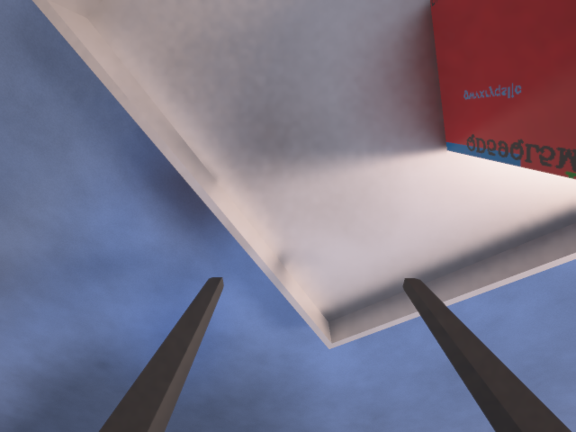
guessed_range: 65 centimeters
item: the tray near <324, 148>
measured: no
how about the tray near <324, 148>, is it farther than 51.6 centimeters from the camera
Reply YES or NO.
NO.
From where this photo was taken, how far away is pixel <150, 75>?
I'd estimate 9.9 centimeters.
